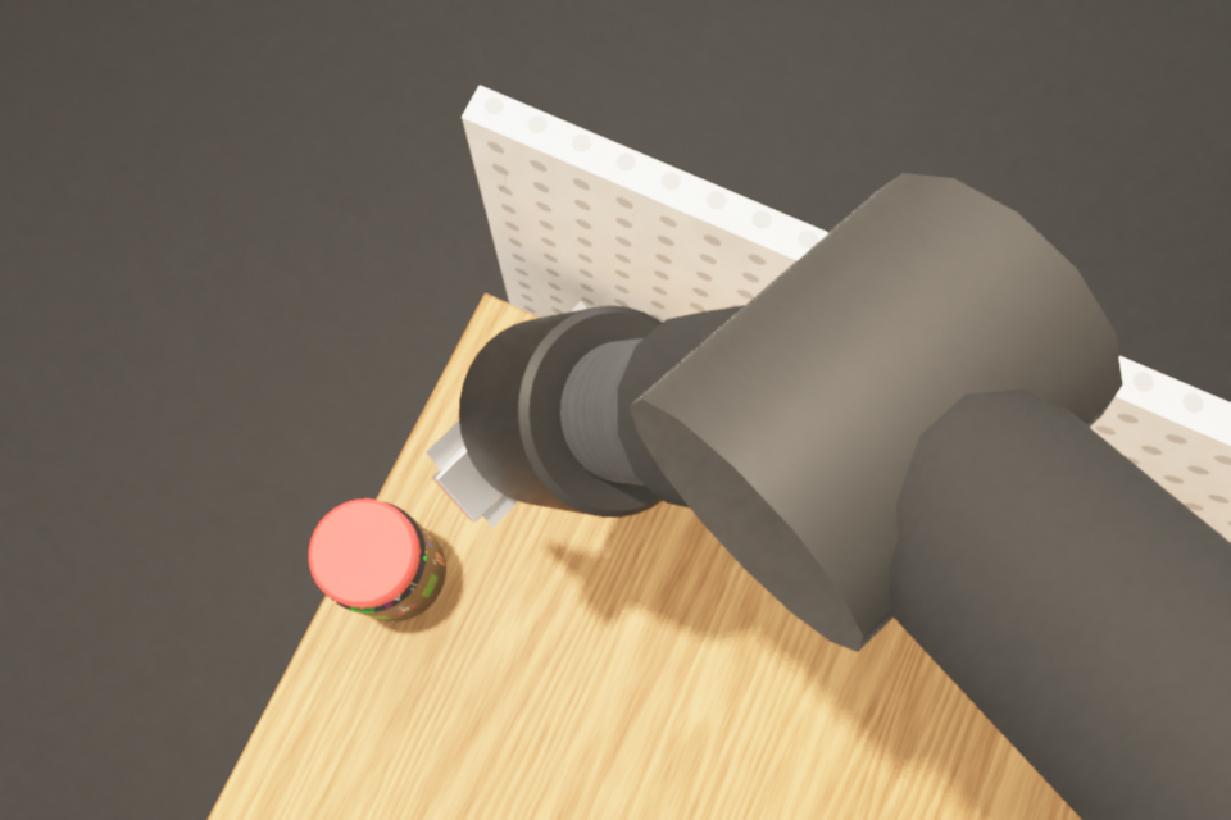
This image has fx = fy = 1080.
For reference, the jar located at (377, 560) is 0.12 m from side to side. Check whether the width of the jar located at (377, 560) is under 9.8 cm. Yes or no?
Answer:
No.
